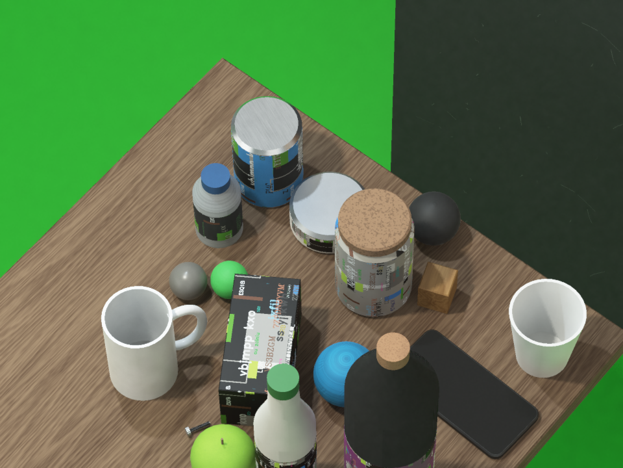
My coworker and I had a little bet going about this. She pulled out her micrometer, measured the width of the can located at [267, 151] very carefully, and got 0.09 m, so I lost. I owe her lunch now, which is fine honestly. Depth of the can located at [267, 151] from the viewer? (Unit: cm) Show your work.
Physical size ≈ 9.0 cm (from the question)
Edges: (232, 153), (302, 151)
Apparent size = √((302 - 232)² + (153 - 151)²) = 70 px
Focal length ≈ 2700 px
Distance from the camera = focal length × physical size / apparent size = 2700 × 9.0 / 70 = 347.1 cm
